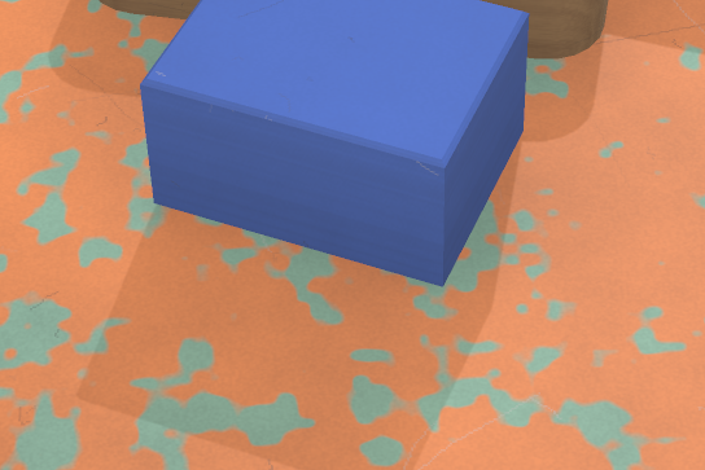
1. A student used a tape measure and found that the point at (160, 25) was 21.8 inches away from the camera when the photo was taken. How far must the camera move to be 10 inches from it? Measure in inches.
That would be 11.8 inches.
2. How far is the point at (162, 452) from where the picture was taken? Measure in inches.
18.1 inches from the camera.
